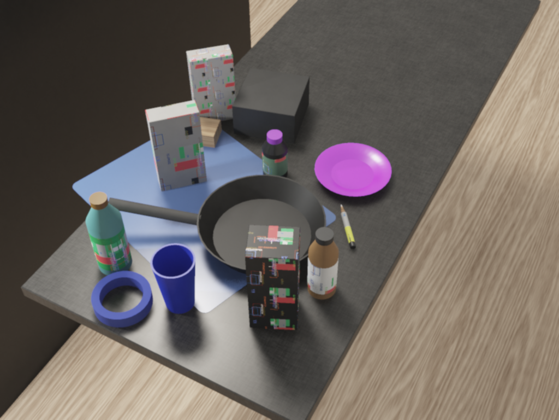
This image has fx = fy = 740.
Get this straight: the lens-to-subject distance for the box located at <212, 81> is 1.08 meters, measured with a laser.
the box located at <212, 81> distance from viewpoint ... 1.08 meters
